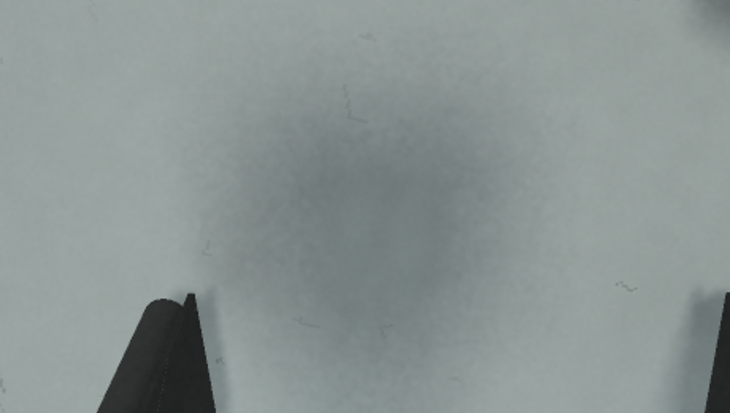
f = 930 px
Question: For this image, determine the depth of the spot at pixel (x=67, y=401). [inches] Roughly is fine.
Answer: 6

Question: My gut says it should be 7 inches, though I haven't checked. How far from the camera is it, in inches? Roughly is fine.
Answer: 6

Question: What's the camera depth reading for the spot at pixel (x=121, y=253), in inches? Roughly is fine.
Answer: 5

